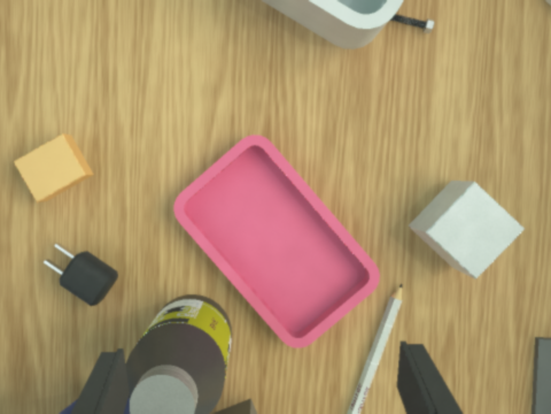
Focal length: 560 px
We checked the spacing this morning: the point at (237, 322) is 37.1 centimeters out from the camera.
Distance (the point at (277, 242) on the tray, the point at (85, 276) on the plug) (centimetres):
12.3
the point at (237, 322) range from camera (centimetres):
37.1
